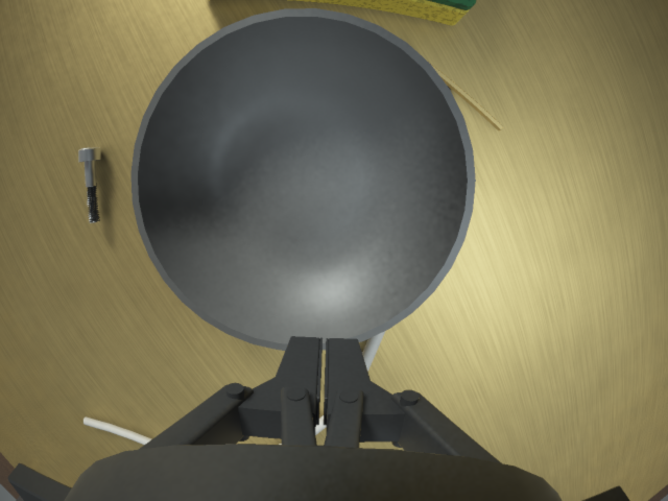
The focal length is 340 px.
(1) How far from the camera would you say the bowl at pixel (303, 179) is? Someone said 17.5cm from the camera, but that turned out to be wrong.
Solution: 13.2cm
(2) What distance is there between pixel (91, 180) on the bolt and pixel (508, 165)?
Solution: 18.7cm
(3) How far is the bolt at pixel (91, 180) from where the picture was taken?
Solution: 12.7cm
